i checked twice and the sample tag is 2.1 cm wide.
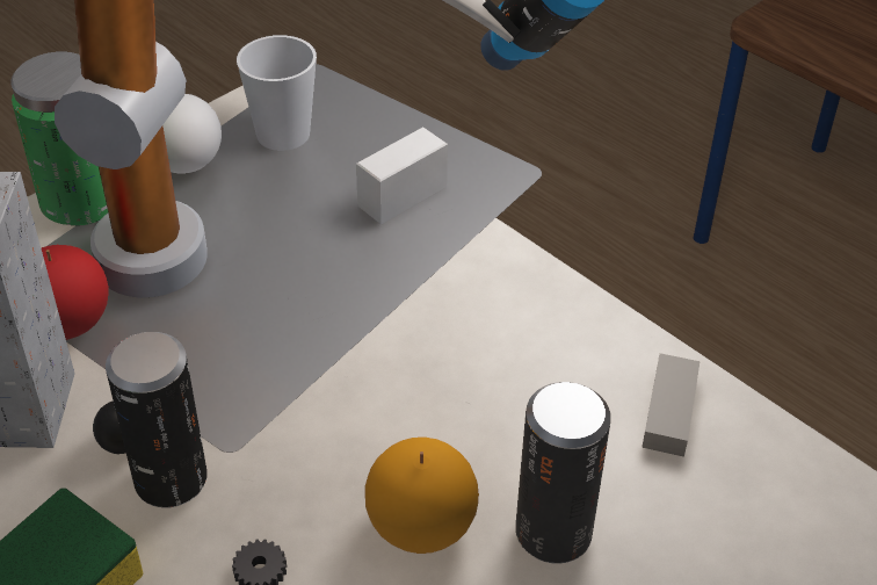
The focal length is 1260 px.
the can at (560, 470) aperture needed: 5.1 cm
